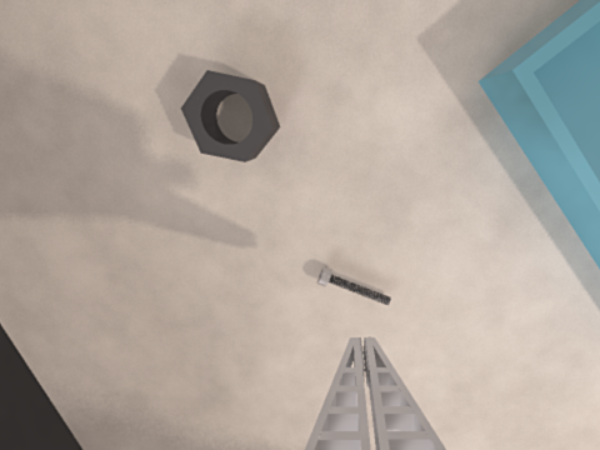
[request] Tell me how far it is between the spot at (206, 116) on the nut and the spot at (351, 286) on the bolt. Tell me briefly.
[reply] It's about 121 mm.
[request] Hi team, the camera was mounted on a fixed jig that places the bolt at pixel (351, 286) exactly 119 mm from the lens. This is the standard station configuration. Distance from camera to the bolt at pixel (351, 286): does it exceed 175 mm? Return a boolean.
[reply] false
